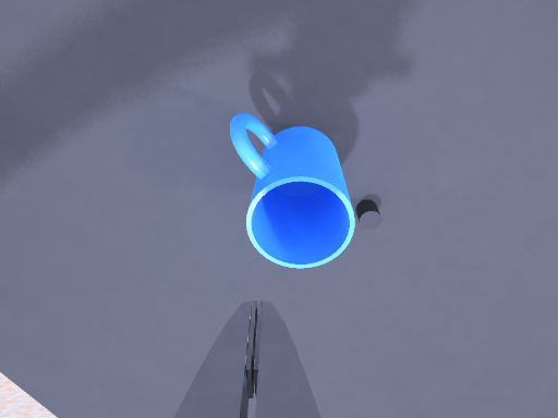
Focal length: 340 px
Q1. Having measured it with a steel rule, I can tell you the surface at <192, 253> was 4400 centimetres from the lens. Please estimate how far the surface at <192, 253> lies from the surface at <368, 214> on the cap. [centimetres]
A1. approximately 18 centimetres

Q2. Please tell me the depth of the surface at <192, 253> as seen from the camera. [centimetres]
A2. About 35 centimetres, going by the photo. Is 4400 centimetres a typo?

